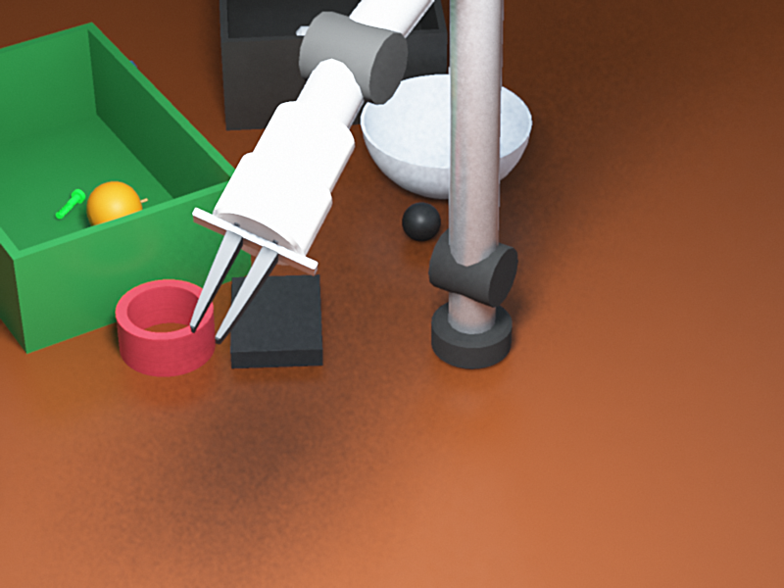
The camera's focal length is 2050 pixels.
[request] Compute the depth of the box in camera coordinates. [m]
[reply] 2.09 metres.
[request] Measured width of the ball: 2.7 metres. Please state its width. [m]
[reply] It looks closer to 0.04 metres, so I'd double-check that 2.7 metres.
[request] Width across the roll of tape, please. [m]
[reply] 0.1 metres.
